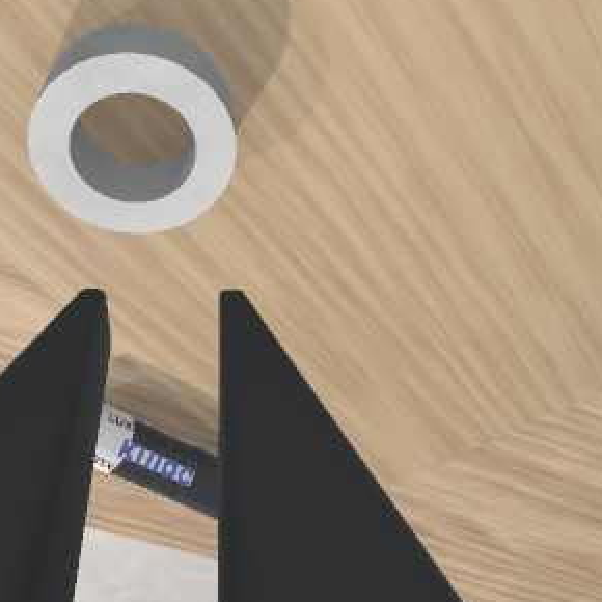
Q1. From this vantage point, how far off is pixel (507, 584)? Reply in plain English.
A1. The distance between the lens and pixel (507, 584) is 38 cm.

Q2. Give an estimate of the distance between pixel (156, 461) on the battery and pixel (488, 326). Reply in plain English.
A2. The 3D distance between pixel (156, 461) on the battery and pixel (488, 326) comes to 12.6 cm.

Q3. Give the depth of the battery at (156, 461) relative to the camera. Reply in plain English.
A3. The range from the camera to the battery at (156, 461) is 26.2 cm.

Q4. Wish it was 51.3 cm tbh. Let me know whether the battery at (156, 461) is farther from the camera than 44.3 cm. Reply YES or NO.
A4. NO

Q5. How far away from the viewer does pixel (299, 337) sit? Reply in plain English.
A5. Relative to the camera, pixel (299, 337) sits at a depth of 25.1 cm.

